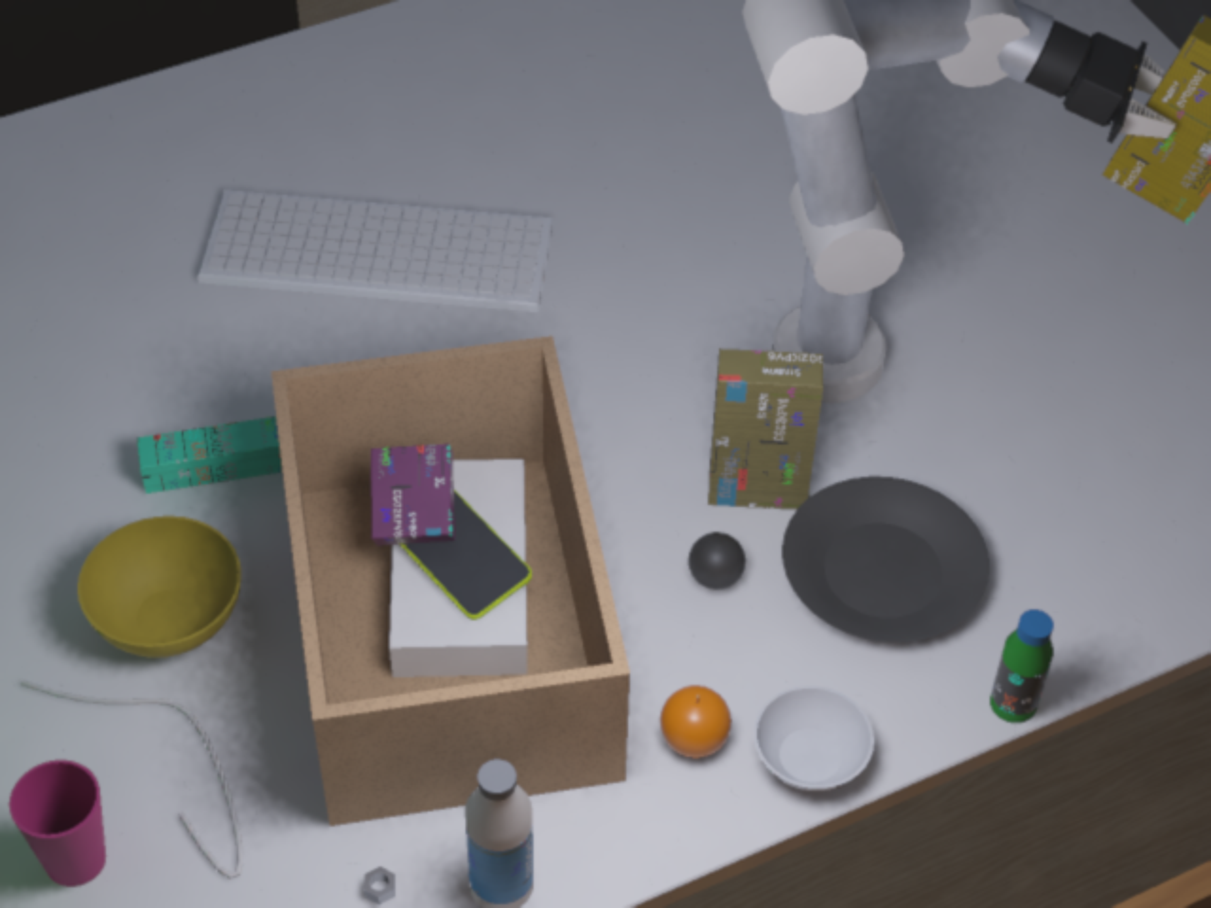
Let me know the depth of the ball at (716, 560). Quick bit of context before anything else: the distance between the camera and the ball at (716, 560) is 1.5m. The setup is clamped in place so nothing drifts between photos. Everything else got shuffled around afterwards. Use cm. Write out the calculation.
Distance = 150.0 cm (from the question)
So the depth is 150.0 cm.
